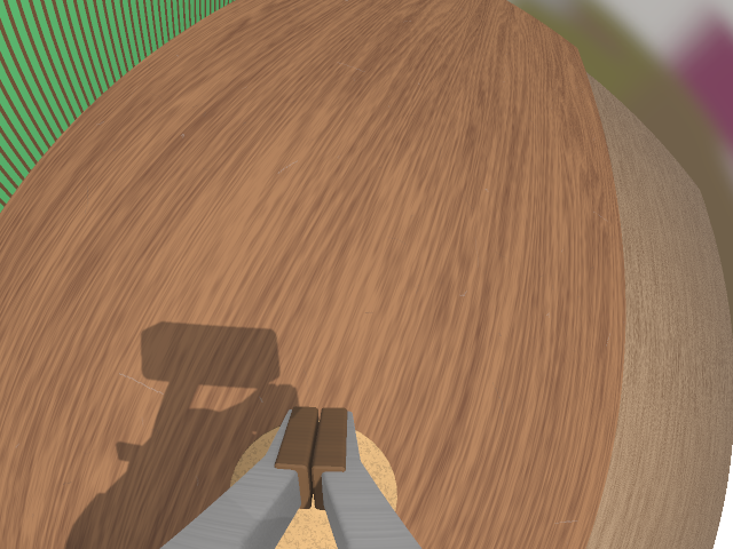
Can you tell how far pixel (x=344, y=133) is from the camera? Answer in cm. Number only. 23.9
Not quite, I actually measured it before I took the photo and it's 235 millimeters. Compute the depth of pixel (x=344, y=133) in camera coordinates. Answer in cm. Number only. 23.5
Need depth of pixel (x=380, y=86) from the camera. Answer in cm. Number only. 26.8
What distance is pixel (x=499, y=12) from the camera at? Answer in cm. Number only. 47.1
